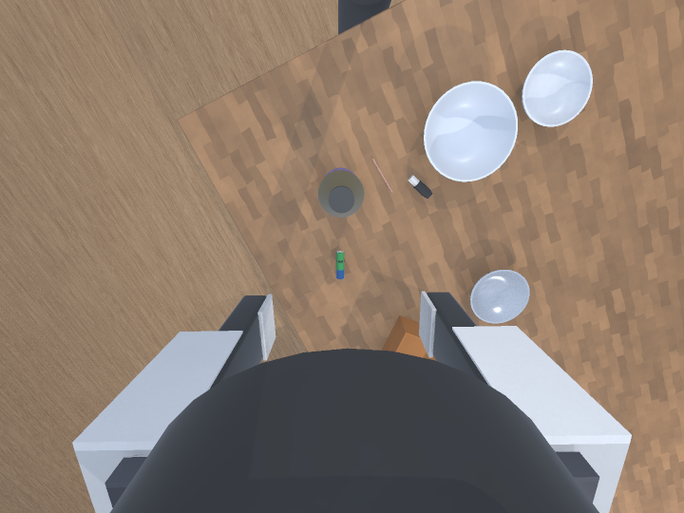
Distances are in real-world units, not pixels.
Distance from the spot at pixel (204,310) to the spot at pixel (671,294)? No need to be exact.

roughly 158 centimetres

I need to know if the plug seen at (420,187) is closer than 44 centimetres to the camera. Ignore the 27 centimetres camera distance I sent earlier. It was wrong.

no

